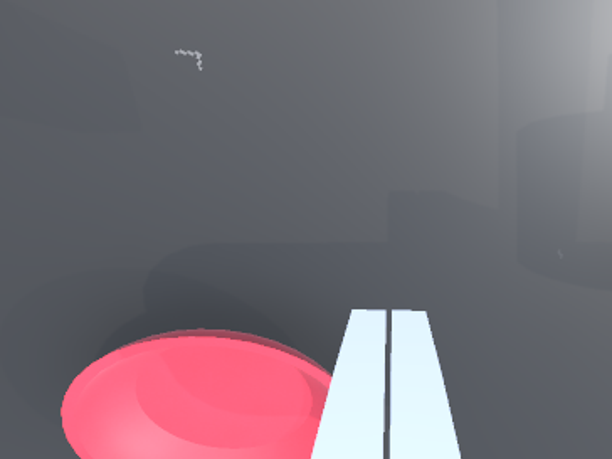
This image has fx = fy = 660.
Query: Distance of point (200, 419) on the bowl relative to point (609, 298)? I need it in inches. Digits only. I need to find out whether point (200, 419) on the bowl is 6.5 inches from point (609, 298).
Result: 4.6
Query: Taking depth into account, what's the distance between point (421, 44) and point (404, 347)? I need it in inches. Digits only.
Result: 2.3
